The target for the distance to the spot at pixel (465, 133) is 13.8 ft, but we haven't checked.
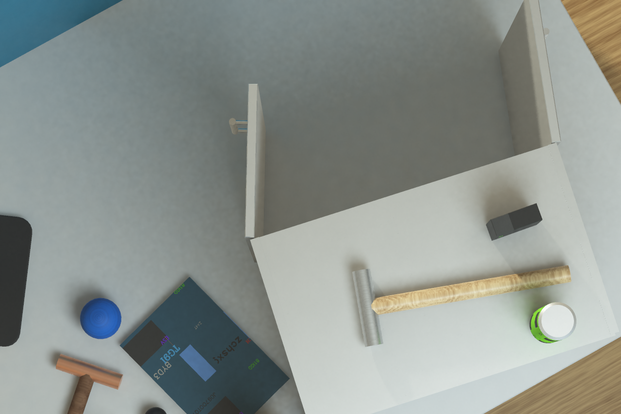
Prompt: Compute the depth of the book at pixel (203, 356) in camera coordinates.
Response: 12.2 ft

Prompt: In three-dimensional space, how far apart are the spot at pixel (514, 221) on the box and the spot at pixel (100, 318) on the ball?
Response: 2.8 ft

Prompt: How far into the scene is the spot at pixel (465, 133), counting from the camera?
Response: 12.4 ft

